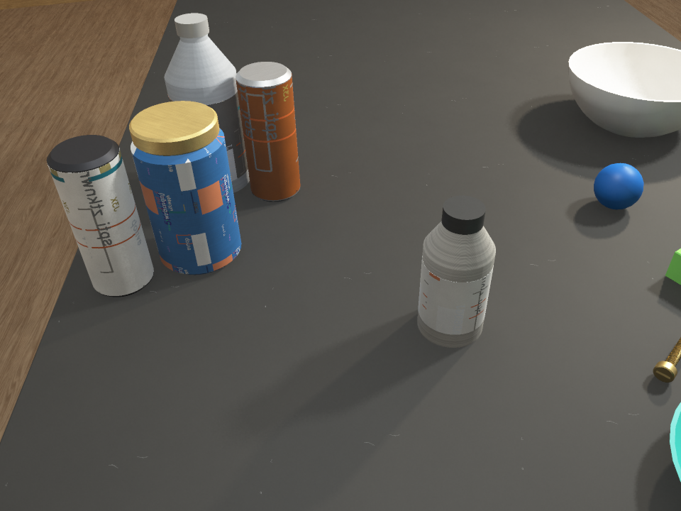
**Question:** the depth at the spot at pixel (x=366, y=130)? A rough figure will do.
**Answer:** 77 centimeters

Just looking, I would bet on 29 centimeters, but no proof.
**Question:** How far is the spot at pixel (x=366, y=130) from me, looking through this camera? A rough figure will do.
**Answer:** 77 centimeters

